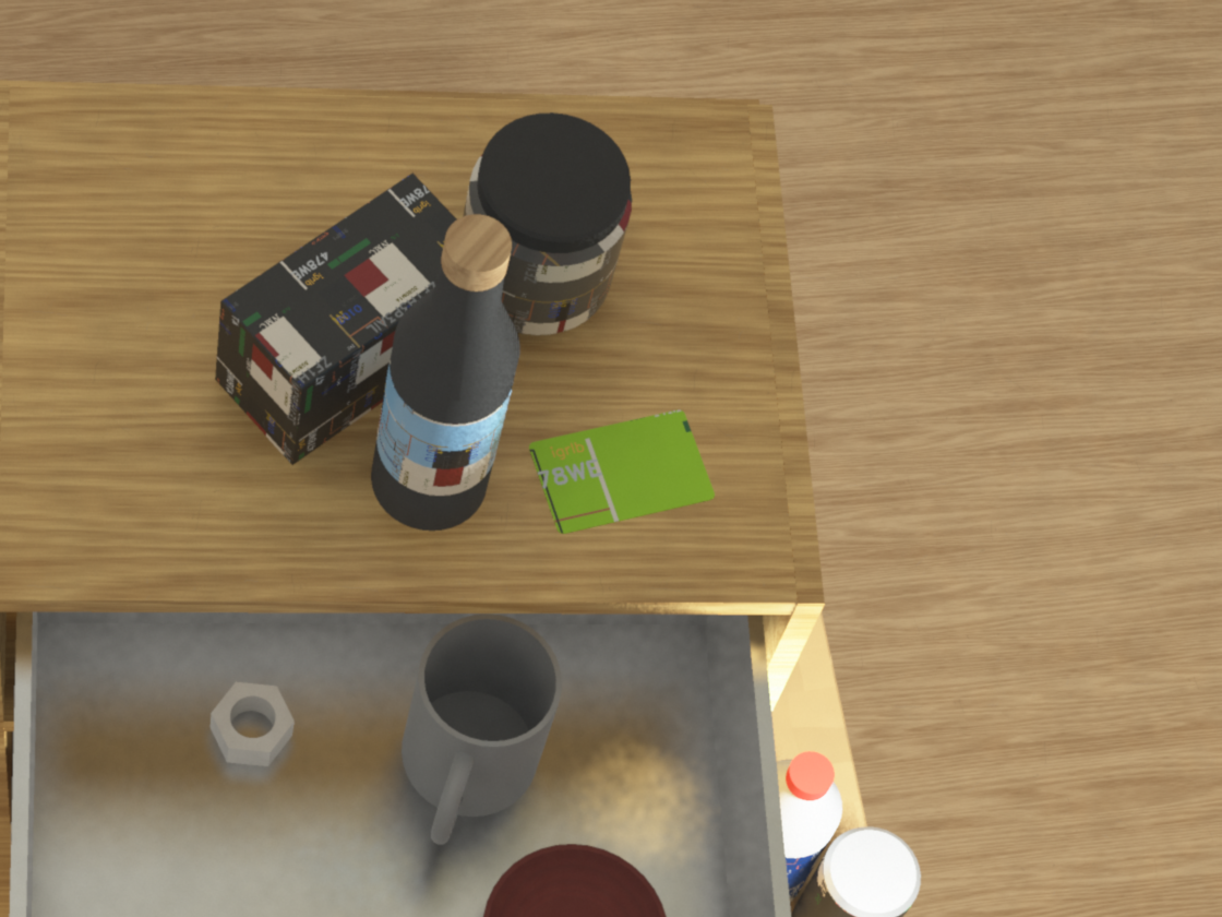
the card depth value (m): 1.6
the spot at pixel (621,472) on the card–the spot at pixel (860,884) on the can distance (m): 0.6
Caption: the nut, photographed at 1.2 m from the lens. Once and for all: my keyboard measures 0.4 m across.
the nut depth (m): 1.2
